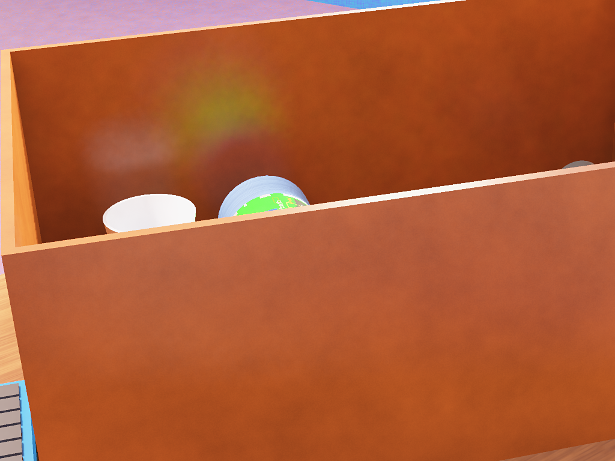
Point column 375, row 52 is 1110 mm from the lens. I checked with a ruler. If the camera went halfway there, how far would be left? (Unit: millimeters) 555 mm.
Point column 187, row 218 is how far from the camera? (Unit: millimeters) 1067 mm.
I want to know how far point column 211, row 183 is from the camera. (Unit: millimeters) 1130 mm.
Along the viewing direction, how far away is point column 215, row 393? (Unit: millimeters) 764 mm.
